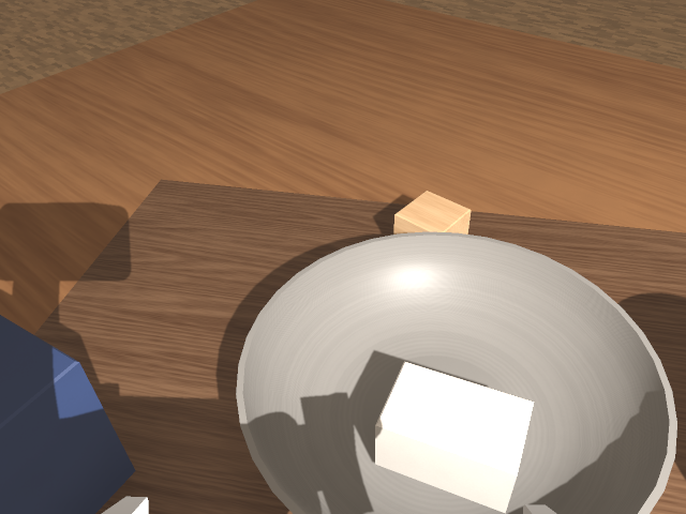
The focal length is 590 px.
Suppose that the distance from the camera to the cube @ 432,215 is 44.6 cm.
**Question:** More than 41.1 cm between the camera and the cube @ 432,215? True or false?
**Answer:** true

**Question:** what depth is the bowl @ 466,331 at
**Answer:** It's 40 cm away.

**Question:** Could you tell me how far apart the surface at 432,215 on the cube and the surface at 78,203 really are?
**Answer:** Straight line: 33.4 cm.

